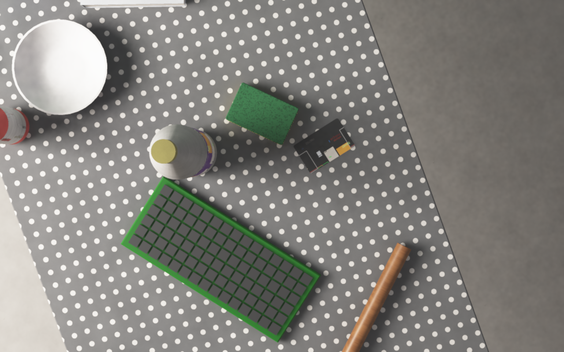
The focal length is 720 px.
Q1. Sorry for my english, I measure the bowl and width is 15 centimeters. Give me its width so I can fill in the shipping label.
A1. 15 centimeters

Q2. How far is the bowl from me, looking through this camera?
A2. 119 centimeters

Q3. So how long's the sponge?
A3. 10 centimeters

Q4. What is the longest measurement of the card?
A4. 9 centimeters

